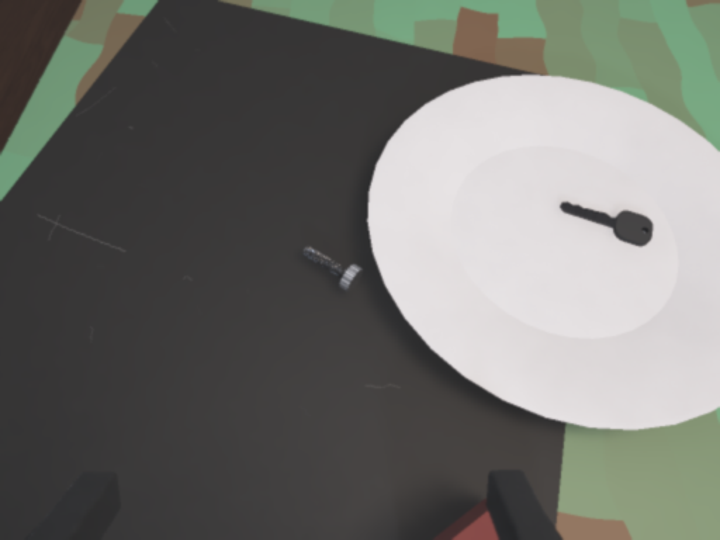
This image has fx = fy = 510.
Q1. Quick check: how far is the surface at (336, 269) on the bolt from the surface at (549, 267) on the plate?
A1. 4.5 inches

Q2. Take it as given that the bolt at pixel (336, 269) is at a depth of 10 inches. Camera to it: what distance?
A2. 10 inches

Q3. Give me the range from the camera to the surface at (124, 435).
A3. 8.7 inches

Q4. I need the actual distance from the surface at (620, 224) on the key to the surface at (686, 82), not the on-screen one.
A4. 5.7 inches

